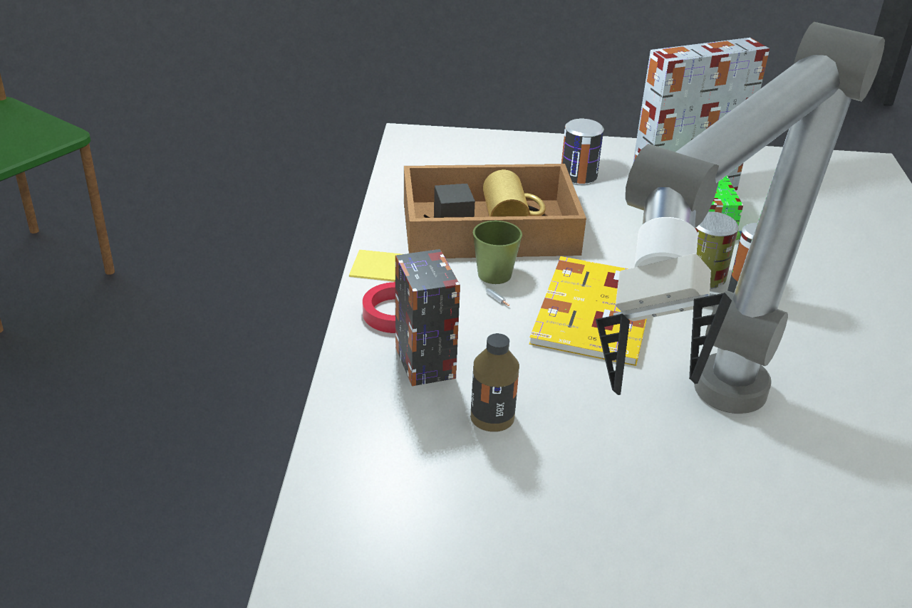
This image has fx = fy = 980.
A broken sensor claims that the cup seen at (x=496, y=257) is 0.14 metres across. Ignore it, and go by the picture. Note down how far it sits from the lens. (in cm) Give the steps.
Real span ≈ 6.8 cm
Edges: (475, 252), (517, 252)
Apparent span = 517 - 475 = 42 px
Distance from the camera = focal length × real span / apparent span = 980 × 6.8 / 42 = 158.7 cm
